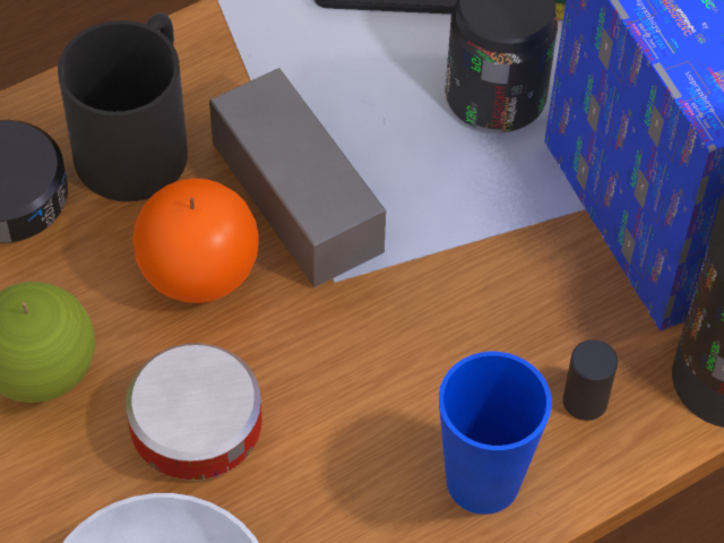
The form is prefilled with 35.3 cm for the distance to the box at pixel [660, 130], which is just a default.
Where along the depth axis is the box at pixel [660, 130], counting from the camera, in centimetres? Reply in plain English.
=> Depth: 120.5 cm.
